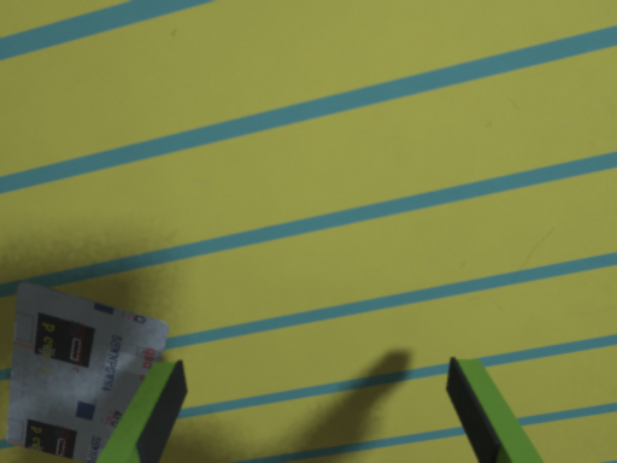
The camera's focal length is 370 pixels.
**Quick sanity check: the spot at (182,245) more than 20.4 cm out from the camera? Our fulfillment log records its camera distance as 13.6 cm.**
No

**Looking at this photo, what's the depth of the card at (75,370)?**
15.8 cm

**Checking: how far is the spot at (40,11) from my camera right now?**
10.8 cm

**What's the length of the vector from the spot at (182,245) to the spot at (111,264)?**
2.9 cm

